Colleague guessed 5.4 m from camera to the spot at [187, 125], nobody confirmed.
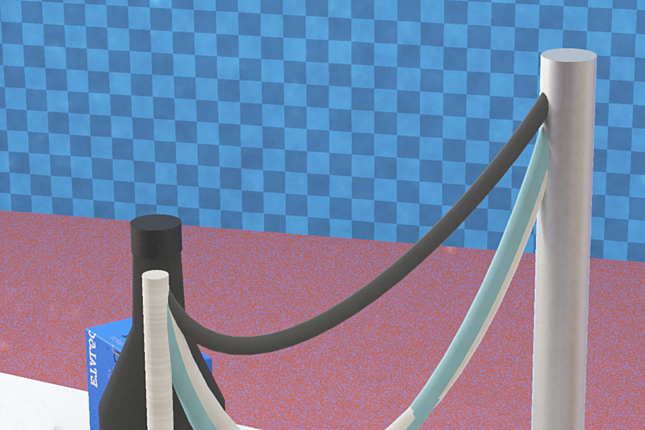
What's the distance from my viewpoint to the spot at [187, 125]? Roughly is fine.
about 4.8 m

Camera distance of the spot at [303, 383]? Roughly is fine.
about 4 m

